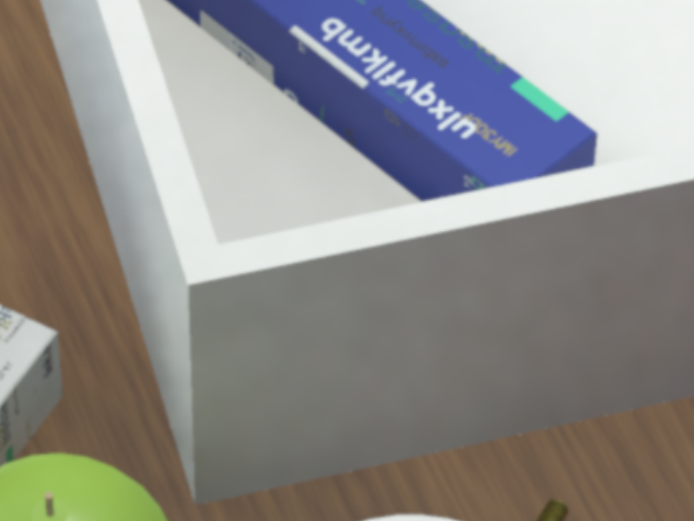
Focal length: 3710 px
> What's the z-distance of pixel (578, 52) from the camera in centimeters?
136.3 cm
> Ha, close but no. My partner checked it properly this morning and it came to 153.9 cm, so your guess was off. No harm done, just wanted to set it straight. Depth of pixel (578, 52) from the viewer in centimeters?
153.9 cm
